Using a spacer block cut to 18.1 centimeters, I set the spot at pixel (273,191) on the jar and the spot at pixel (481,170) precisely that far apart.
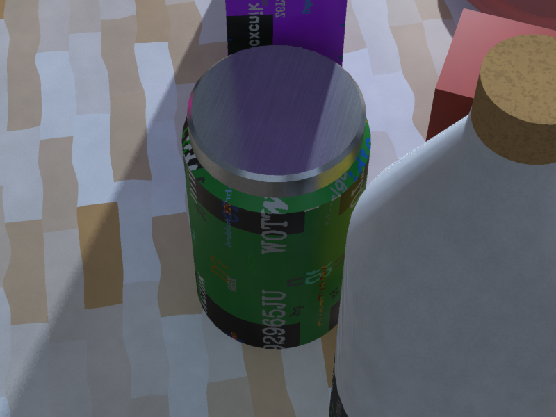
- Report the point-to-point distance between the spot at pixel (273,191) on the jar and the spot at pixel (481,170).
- 18.1 centimeters.
